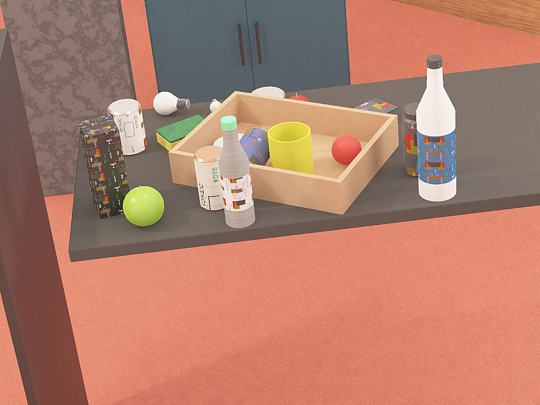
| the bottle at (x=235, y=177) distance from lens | 8.1 ft |
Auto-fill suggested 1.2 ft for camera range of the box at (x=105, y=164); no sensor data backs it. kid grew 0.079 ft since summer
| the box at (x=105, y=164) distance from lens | 8.3 ft |
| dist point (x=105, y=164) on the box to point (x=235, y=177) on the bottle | 0.9 ft |
